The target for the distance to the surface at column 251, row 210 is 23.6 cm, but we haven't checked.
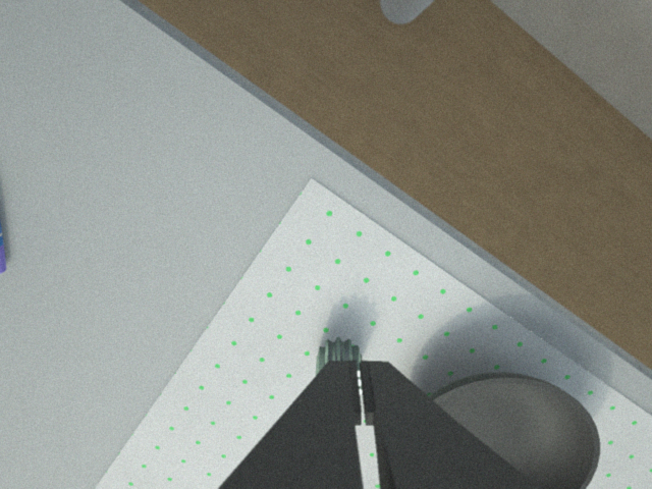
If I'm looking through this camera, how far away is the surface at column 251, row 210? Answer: ~20.3 cm
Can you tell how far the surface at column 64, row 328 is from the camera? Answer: ~22.6 cm
